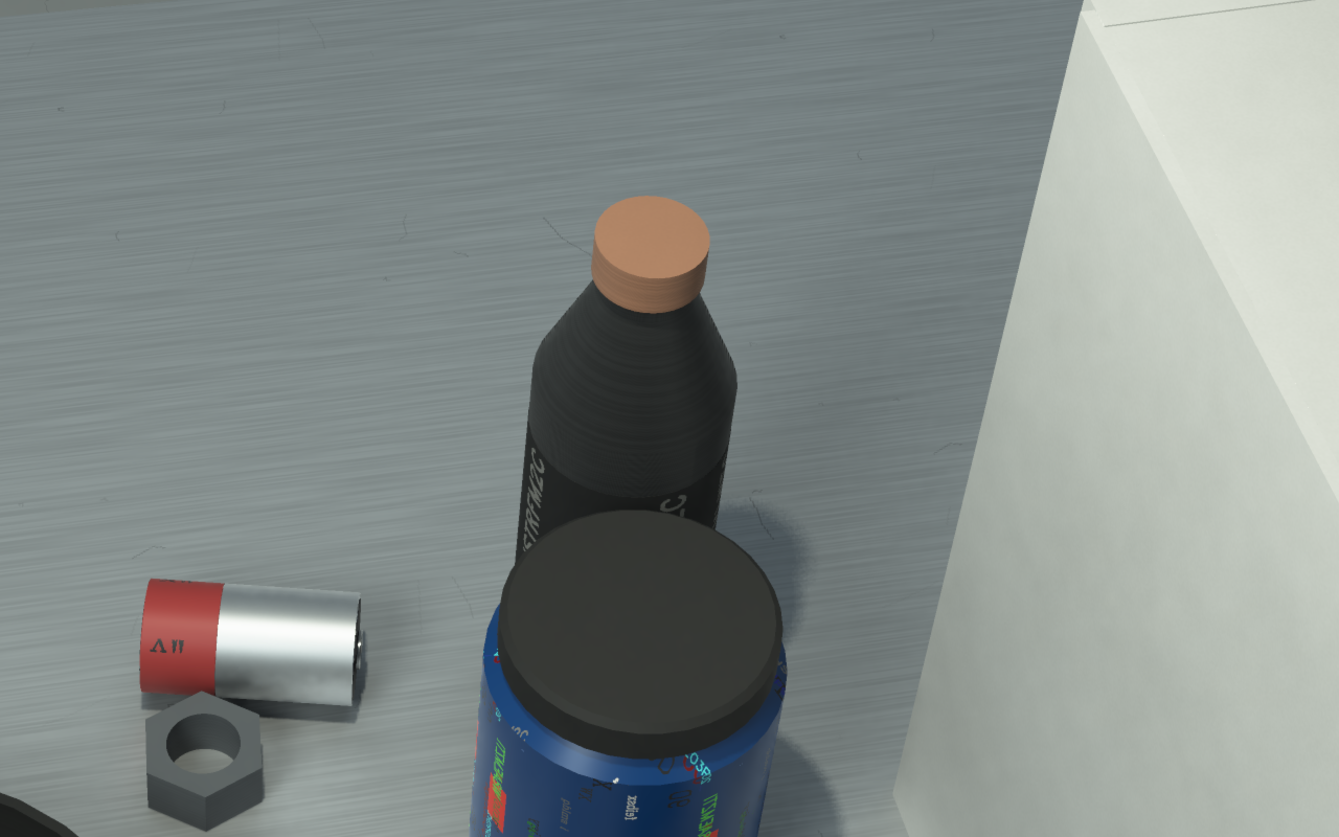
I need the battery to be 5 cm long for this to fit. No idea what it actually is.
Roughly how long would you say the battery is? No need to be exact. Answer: Approximately 6 cm.
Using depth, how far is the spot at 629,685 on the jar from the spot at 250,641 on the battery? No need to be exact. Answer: Approximately 15 cm.
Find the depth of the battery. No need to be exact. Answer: Approximately 97 cm.
